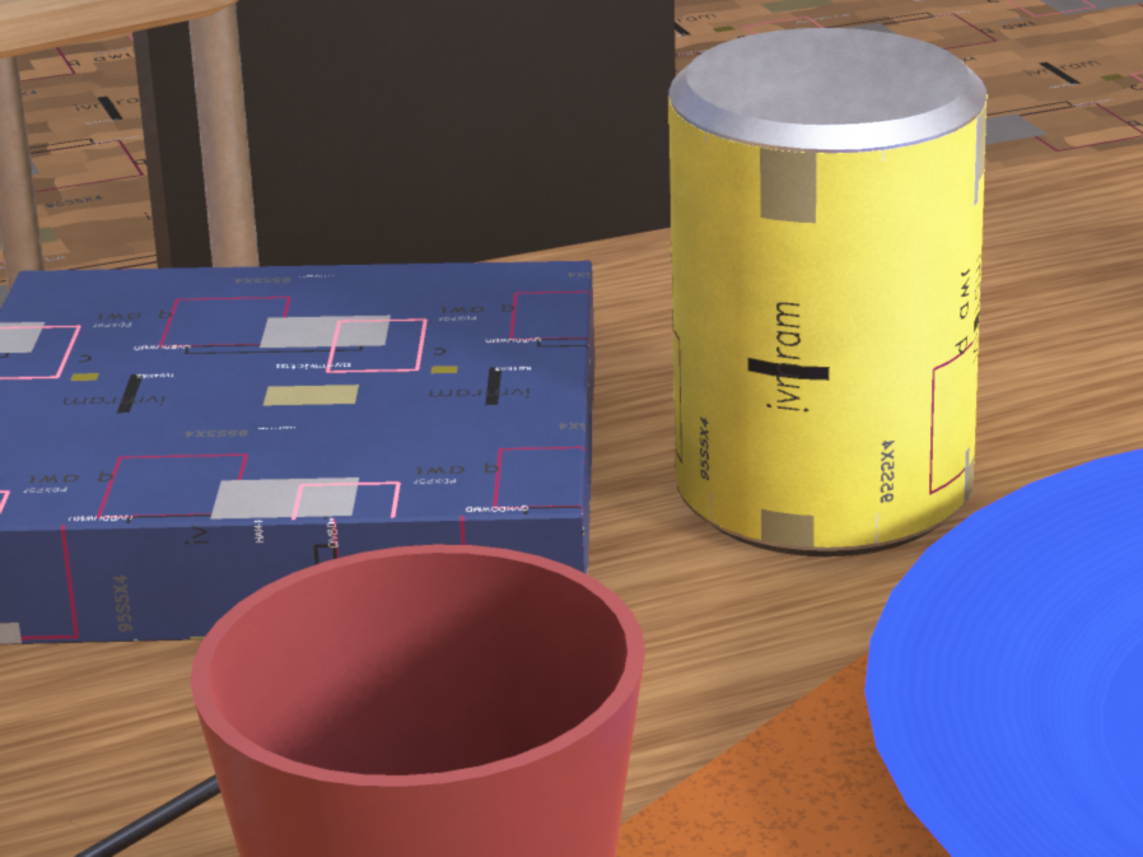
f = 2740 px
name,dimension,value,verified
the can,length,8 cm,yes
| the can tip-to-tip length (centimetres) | 8 |
